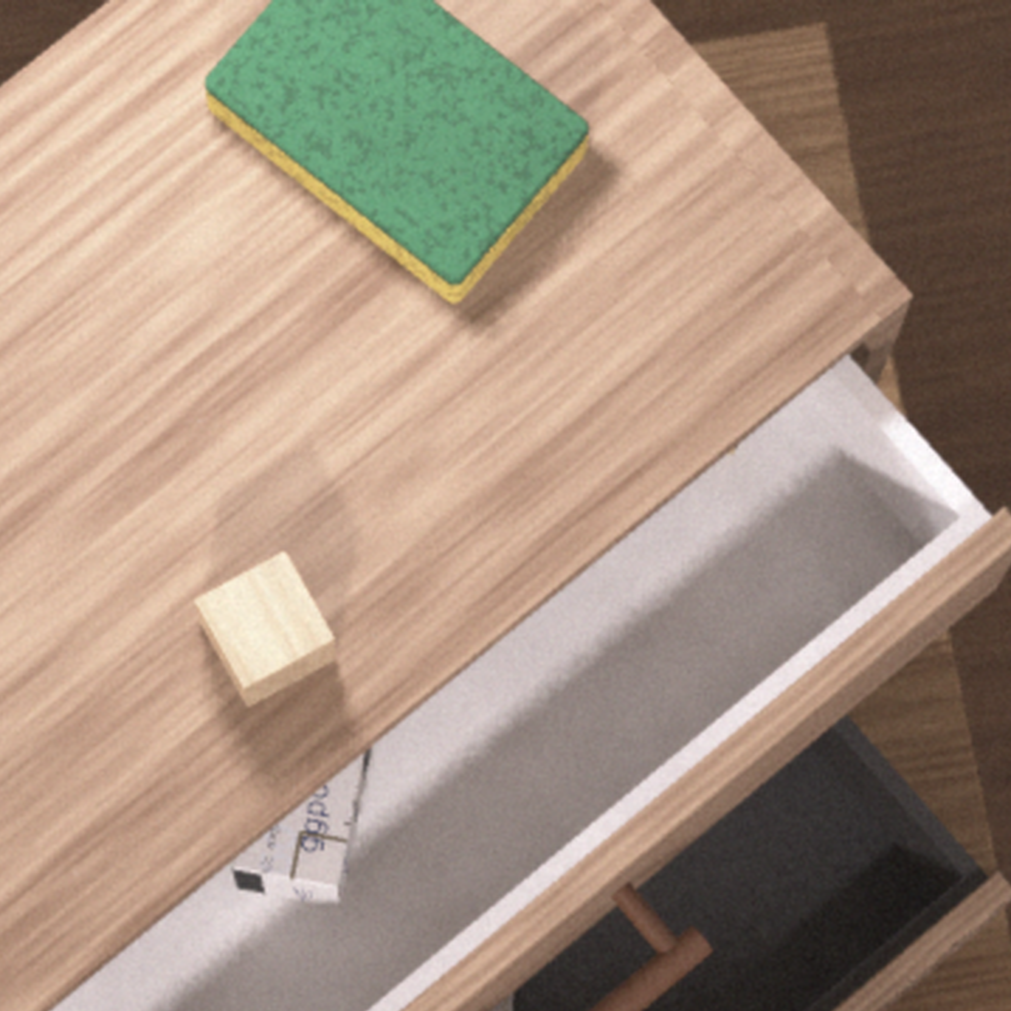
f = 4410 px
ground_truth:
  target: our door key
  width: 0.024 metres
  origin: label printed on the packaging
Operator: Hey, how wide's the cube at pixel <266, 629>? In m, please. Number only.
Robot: 0.03
